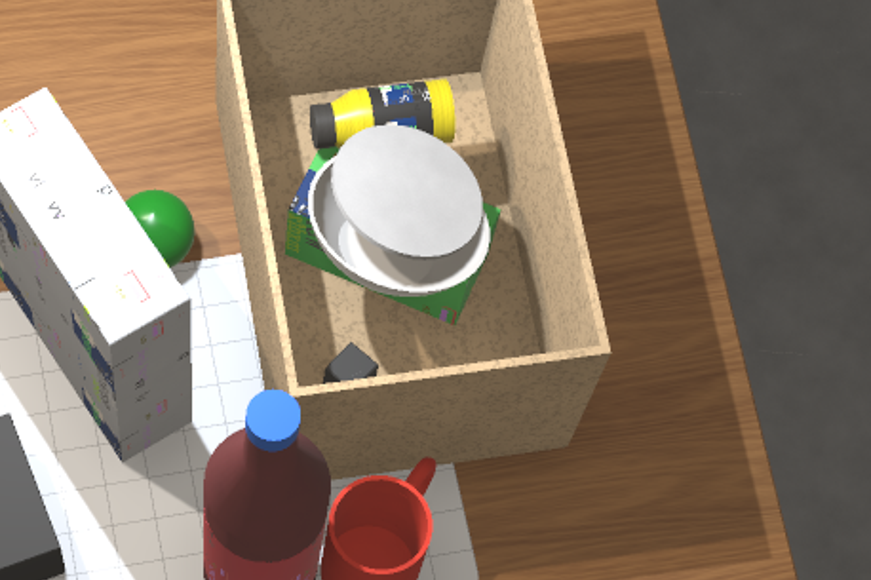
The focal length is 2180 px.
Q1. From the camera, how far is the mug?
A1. 1.48 m.

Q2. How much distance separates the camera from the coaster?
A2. 1.43 m.

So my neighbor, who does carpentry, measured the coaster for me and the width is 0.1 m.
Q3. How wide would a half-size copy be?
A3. 0.05 m.

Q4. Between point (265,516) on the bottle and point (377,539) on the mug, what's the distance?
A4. 0.22 m.

